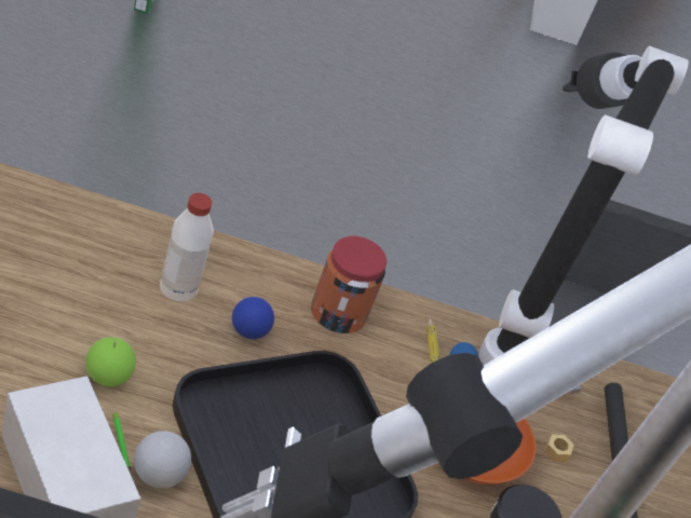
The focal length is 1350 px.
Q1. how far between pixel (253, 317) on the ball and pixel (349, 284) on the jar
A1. 13.3 cm

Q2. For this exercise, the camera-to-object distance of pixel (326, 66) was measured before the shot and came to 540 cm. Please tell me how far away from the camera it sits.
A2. 540 cm

